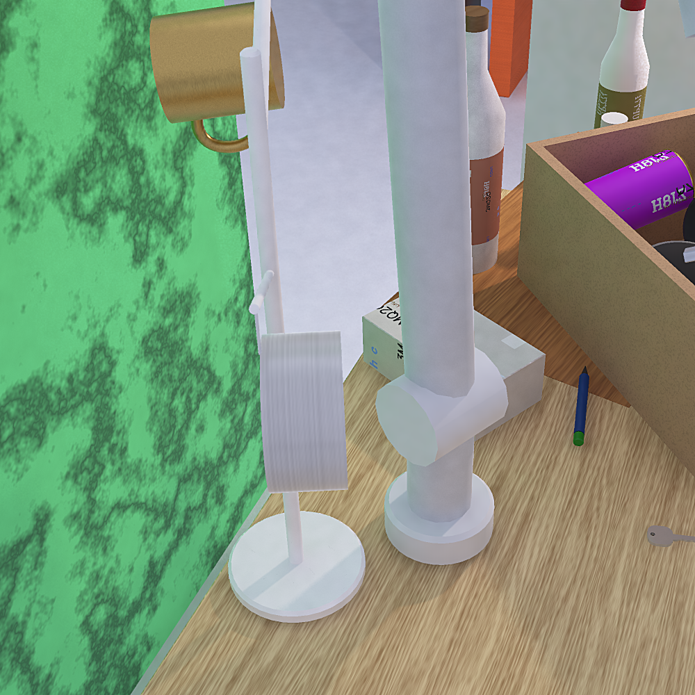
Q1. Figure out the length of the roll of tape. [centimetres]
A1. 9.5 centimetres.

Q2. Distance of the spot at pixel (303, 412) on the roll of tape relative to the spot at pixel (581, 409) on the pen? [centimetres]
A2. 52.2 centimetres.

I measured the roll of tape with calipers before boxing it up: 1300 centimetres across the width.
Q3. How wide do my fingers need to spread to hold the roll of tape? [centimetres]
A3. Roughly 4.8 centimetres. The 1300 centimetres figure must have the wrong number or unit.

